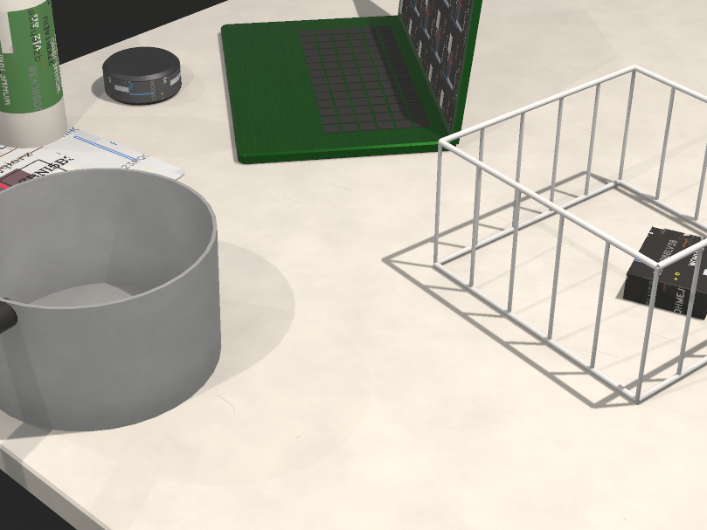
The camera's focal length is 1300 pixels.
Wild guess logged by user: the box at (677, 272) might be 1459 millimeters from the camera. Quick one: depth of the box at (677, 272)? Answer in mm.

1106

